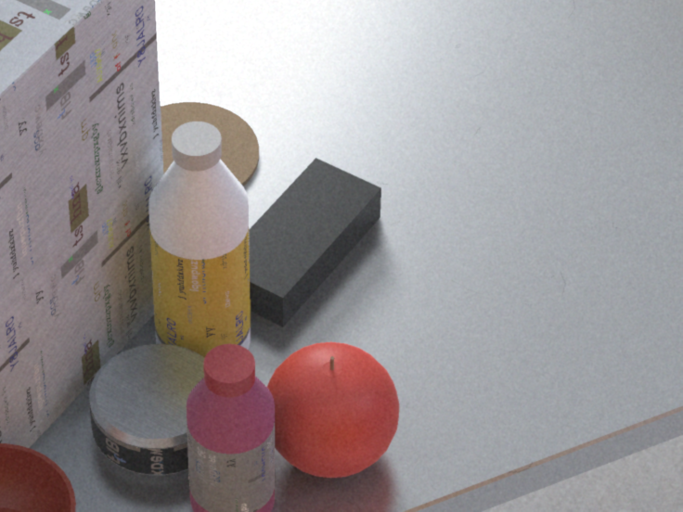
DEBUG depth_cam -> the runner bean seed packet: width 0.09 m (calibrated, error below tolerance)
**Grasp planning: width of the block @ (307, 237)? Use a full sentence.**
Measured across, the block @ (307, 237) comes to 0.06 m.

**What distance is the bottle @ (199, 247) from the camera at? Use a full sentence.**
The scene depth at the bottle @ (199, 247) is 1.53 m.

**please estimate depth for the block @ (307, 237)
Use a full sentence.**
The block @ (307, 237) sits 1.66 m from the camera.

